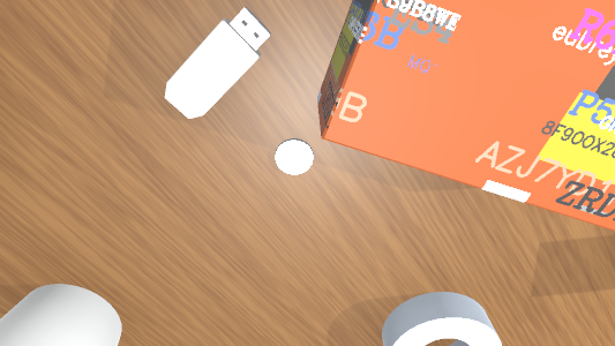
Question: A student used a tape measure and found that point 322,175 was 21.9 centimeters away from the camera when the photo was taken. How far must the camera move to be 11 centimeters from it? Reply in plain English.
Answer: It works out to 10.9 centimeters.

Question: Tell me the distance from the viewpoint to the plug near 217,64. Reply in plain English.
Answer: That's 18.3 centimeters.

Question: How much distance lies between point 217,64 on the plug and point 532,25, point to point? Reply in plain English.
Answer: It comes to 12.3 centimeters.

